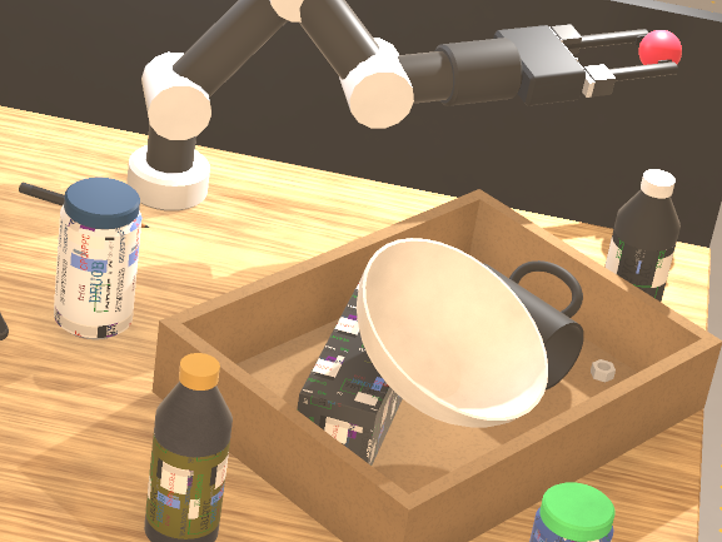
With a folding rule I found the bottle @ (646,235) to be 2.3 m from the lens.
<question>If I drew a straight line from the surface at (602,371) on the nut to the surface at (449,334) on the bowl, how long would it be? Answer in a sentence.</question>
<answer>The distance from the surface at (602,371) on the nut to the surface at (449,334) on the bowl is 0.2 m.</answer>
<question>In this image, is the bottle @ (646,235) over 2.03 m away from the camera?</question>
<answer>Yes.</answer>
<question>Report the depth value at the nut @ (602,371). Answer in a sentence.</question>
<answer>The distance from the camera to the nut @ (602,371) is 2.27 m.</answer>
